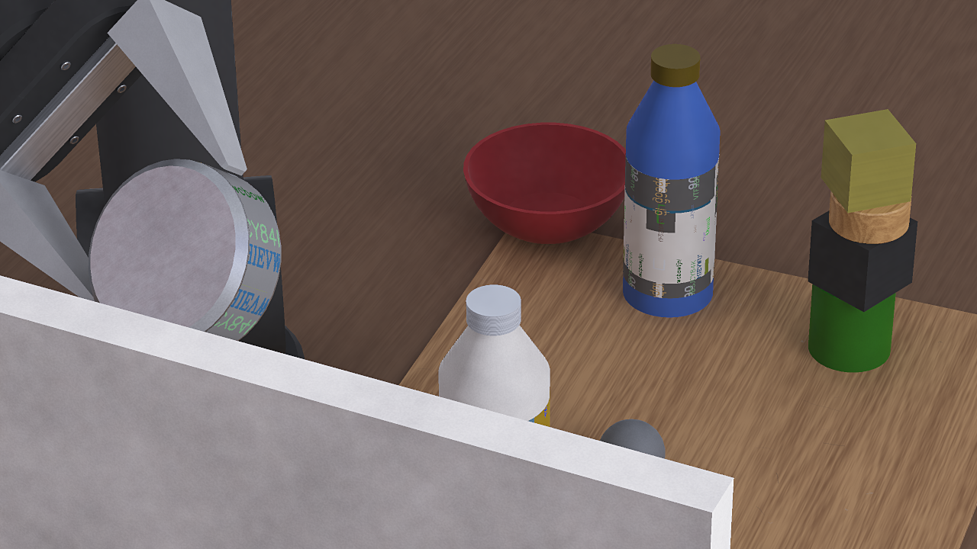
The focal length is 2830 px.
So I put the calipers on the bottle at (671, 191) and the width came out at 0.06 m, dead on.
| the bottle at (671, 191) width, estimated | 0.06 m |
